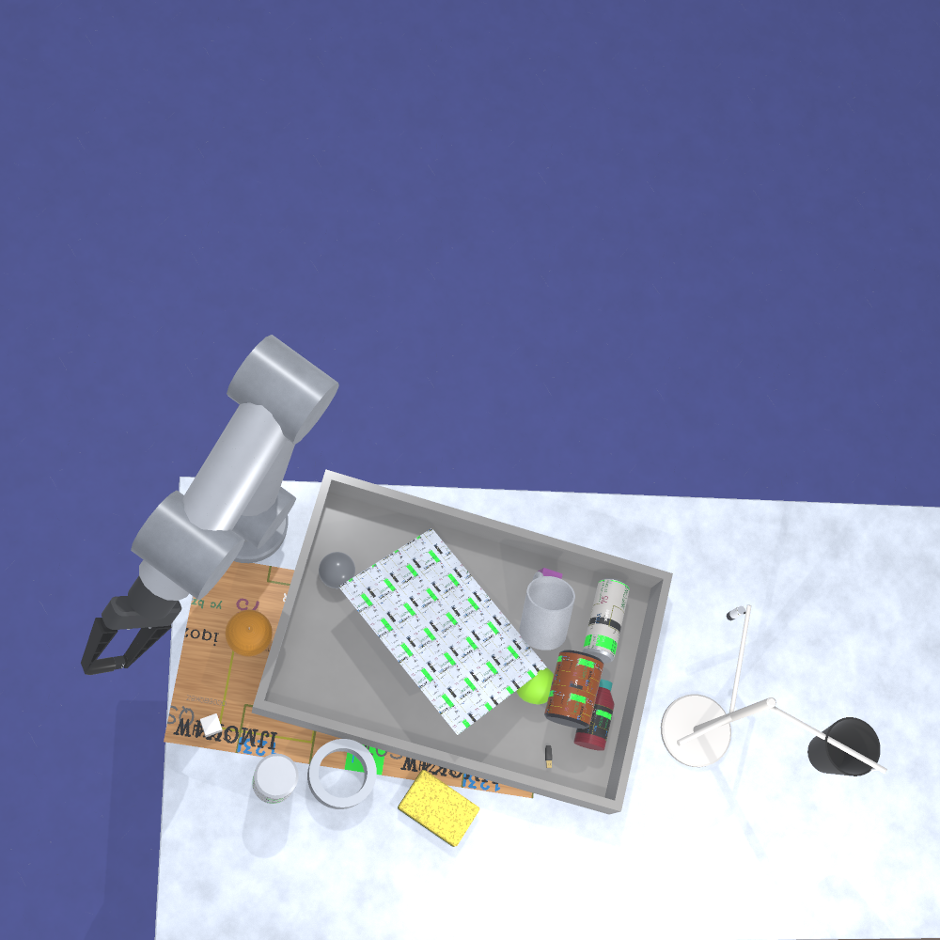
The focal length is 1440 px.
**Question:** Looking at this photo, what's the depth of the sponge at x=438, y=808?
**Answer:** 2.27 meters

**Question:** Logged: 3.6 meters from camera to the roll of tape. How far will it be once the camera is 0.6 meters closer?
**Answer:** 3 meters

